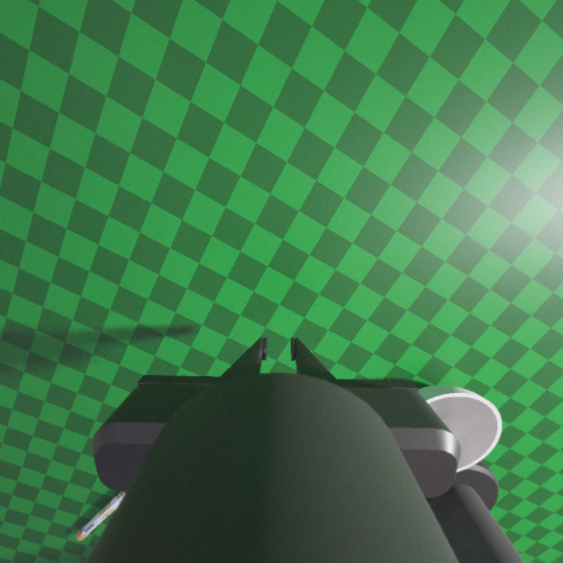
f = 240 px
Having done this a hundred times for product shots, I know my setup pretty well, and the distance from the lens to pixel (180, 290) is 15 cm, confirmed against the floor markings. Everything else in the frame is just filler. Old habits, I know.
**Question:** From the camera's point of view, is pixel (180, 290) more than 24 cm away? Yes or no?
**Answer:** No

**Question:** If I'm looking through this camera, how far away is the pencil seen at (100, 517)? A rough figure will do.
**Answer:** 20 cm

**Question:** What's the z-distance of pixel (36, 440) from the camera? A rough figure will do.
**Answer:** 18 cm

